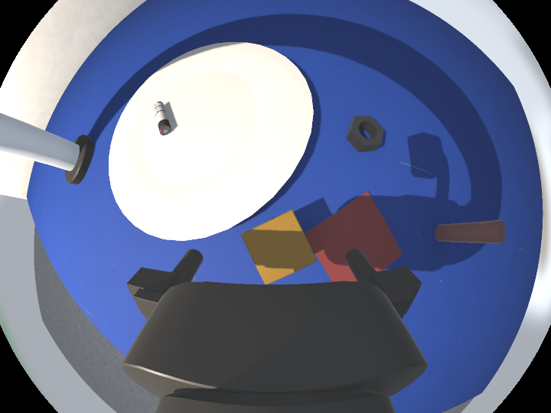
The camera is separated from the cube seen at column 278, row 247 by 12.3 cm.
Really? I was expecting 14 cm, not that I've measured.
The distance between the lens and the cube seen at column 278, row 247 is 12.3 cm.
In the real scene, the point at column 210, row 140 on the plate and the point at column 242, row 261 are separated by 12.4 cm, point to point.
